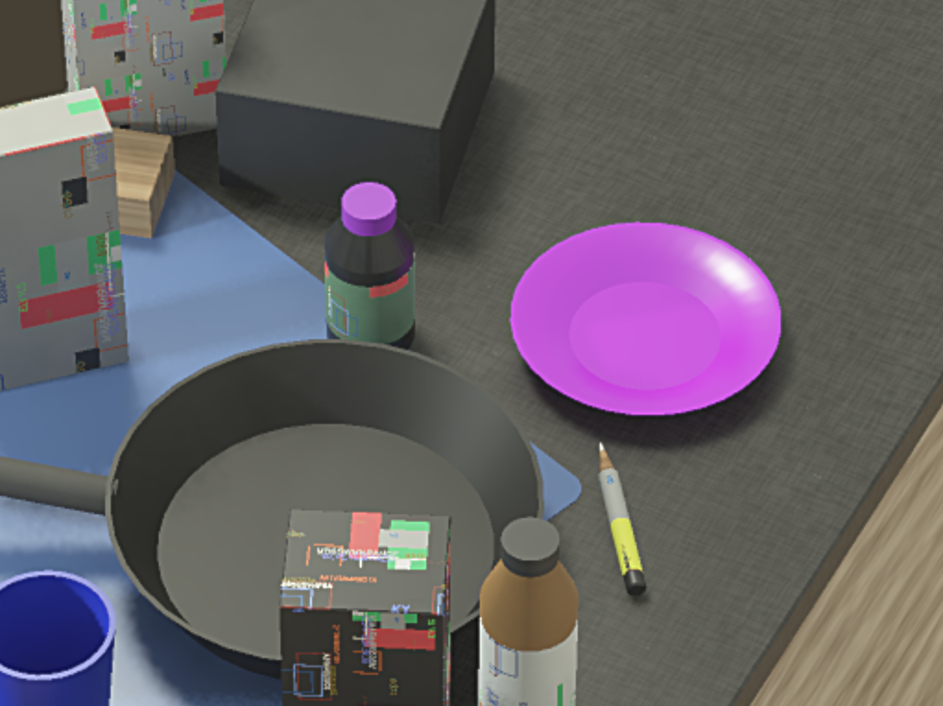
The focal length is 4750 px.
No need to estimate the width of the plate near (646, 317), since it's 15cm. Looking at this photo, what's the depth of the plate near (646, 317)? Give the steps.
Real span = 15.0 cm, as given
Opposite edges: (512, 318), (779, 318)
Apparent span = 779 − 512 = 267 px
Depth = focal length × real span ÷ apparent span = 4750 × 15.0 ÷ 267 = 266.9 cm
